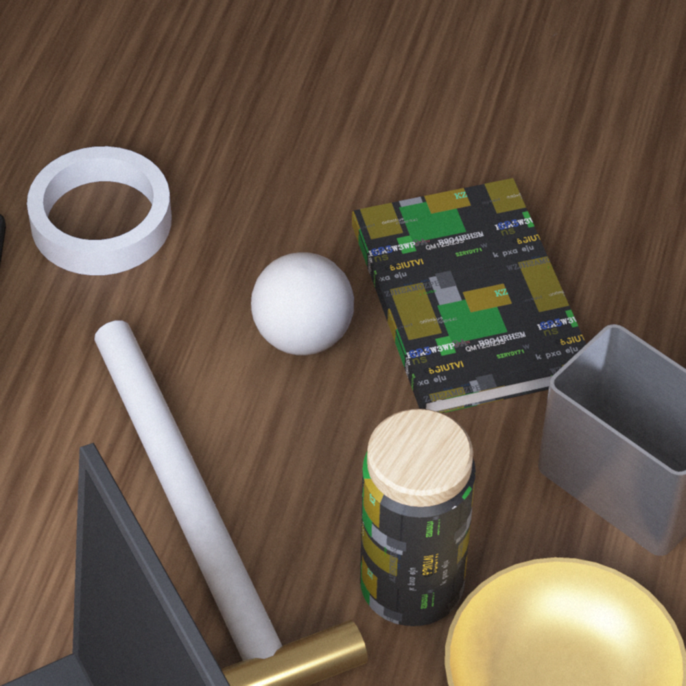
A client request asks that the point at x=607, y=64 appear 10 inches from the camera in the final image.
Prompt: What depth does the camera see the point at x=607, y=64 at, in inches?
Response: 60

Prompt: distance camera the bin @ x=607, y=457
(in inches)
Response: 49

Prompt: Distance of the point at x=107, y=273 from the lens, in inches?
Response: 55

